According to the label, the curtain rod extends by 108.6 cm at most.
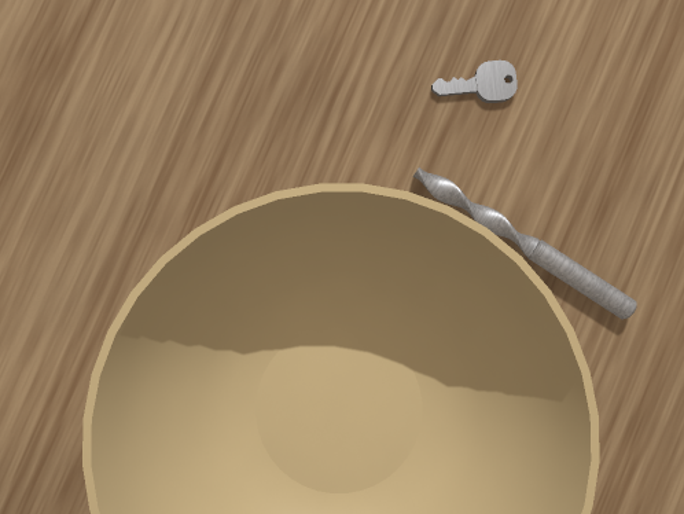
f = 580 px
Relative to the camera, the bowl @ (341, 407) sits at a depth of 25.8 cm.
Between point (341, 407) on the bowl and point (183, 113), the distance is 15.3 cm.
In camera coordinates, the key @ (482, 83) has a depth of 27.1 cm.
